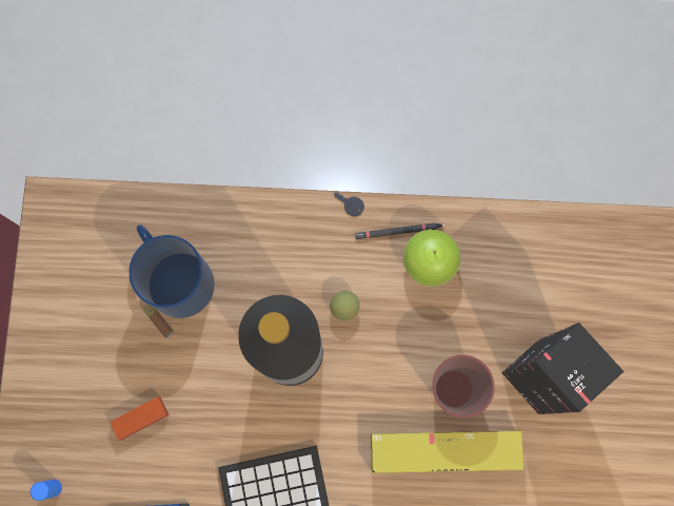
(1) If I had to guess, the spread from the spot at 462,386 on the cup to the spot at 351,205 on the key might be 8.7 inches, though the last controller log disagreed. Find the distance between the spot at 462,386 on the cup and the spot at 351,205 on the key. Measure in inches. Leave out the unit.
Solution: 11.3
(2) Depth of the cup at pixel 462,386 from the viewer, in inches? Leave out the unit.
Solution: 46.2
